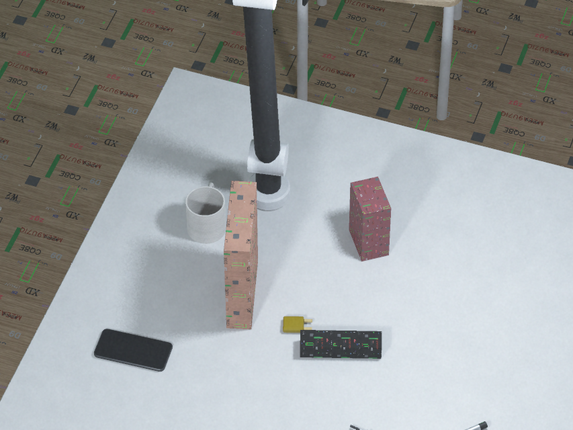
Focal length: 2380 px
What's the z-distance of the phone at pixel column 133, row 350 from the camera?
Close to 507 centimetres.
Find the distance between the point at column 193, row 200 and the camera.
About 526 centimetres.
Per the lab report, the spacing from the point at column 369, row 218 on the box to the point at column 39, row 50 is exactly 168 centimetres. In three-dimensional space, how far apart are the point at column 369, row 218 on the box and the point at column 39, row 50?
Straight line: 168 centimetres.
